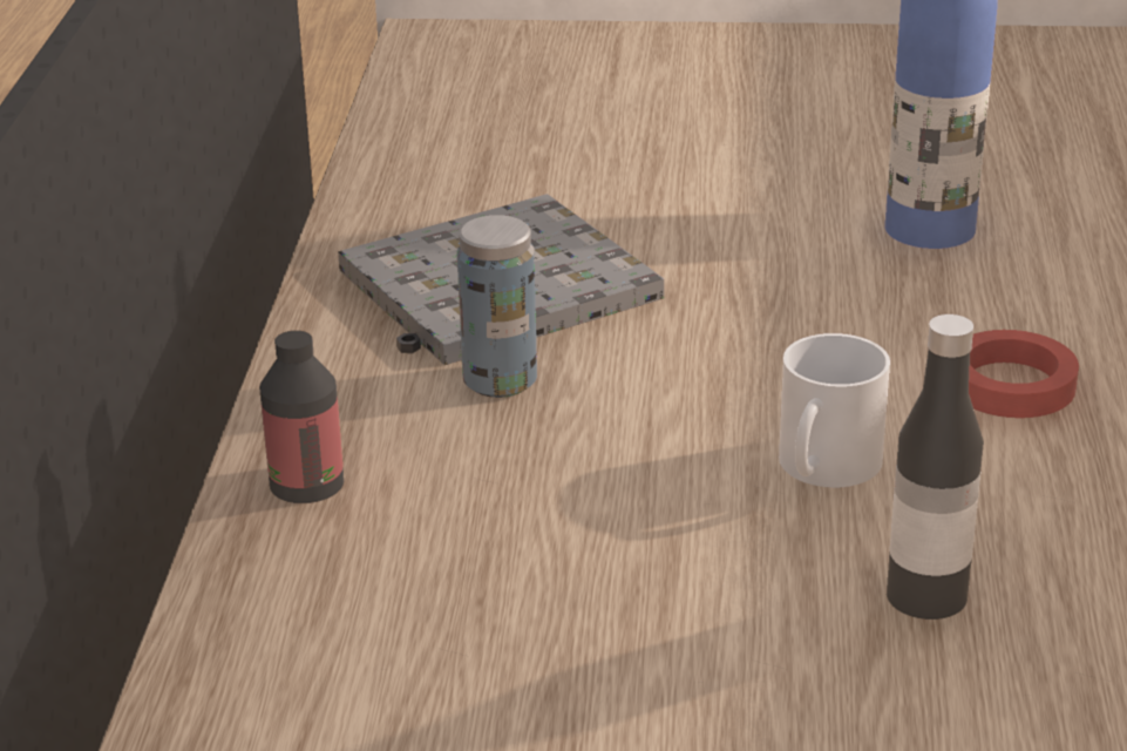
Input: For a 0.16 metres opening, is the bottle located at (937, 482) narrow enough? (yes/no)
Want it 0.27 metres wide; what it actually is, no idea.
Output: Yes
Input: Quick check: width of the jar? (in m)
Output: 0.06 metres
